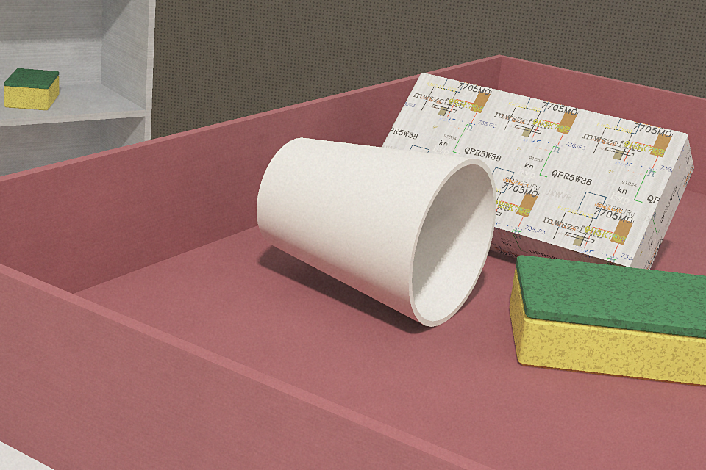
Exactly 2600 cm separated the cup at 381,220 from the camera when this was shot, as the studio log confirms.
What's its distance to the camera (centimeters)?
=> Roughly 57.3 cm. The 2600 cm figure must have the wrong number or unit.
